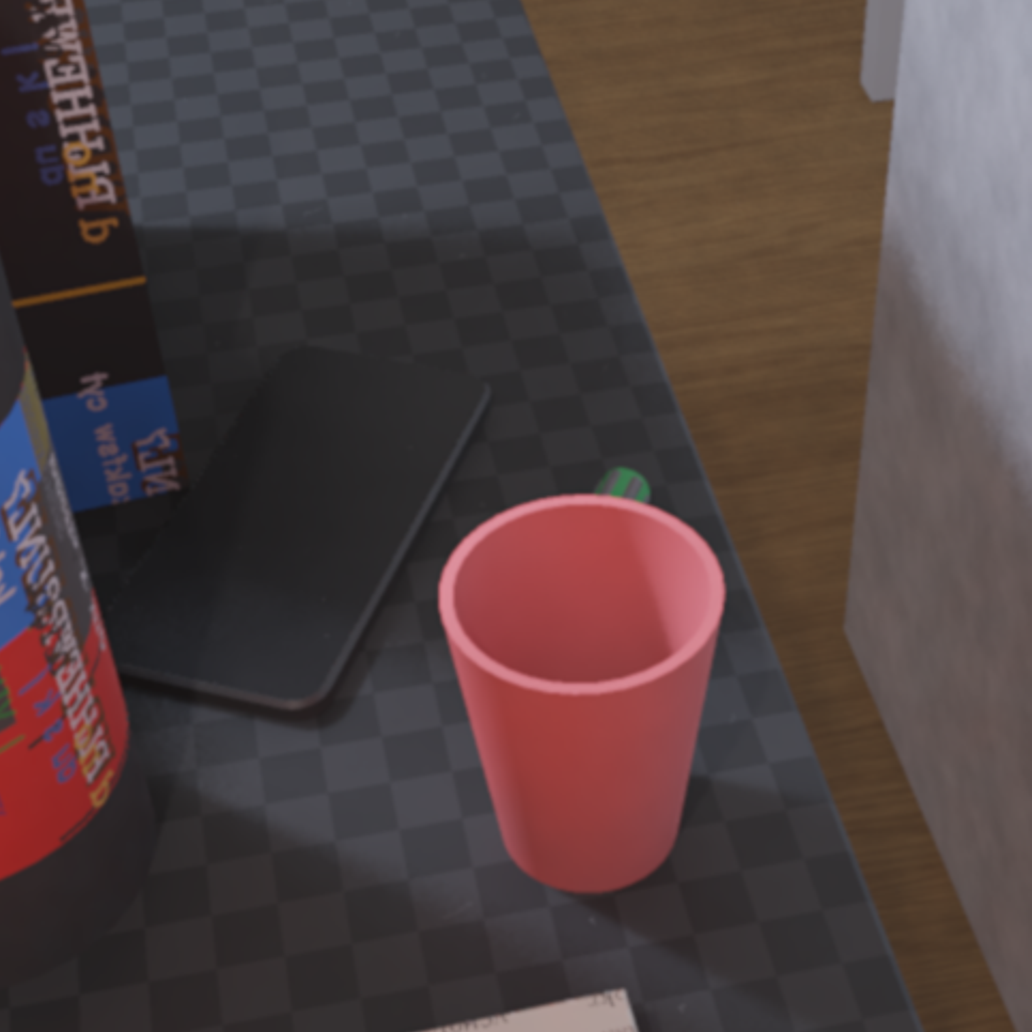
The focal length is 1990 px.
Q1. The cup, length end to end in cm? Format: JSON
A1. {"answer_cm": 10}

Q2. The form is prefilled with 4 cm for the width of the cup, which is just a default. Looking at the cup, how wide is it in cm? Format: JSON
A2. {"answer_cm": 6}

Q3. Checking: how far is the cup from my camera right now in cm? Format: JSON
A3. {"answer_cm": 51}

